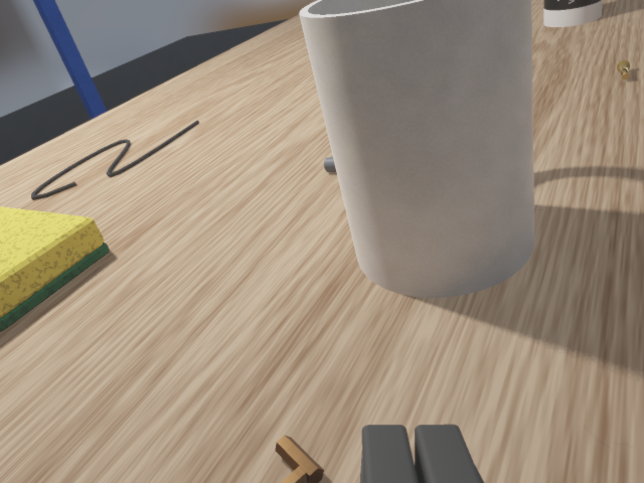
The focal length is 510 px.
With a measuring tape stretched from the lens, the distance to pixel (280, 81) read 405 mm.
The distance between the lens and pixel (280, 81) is 405 mm.
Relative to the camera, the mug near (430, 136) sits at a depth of 119 mm.
